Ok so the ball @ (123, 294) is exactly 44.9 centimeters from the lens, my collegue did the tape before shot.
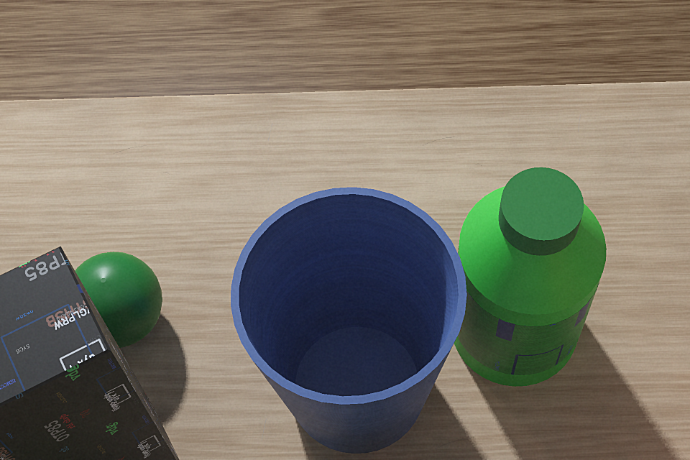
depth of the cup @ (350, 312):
46.4 centimeters
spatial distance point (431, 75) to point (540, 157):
77.6 centimeters
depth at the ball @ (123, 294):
44.9 centimeters
